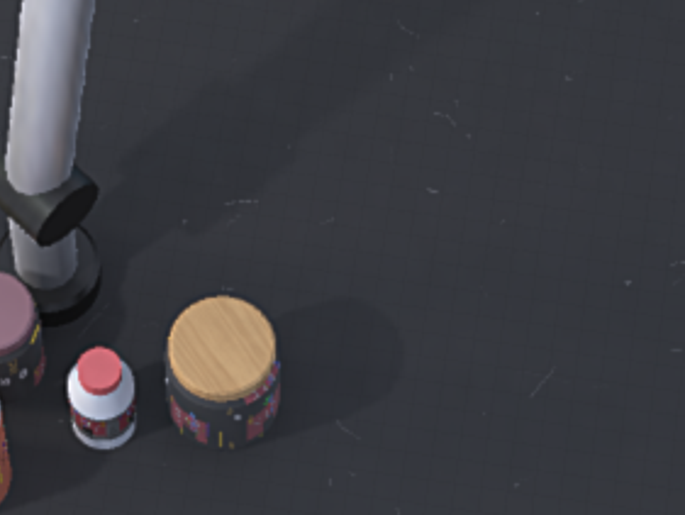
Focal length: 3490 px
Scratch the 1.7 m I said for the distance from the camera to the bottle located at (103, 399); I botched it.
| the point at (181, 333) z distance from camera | 2.4 m. |
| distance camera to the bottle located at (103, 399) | 2.4 m. |
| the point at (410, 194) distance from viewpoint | 2.5 m. |
